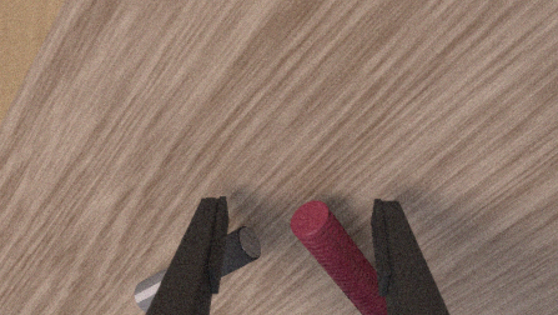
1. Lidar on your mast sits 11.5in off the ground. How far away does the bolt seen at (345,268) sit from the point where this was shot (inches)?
Approximately 5.8in.
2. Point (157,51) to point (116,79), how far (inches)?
They're about 0.5in apart.
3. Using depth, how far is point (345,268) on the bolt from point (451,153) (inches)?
That's roughly 1.7in.
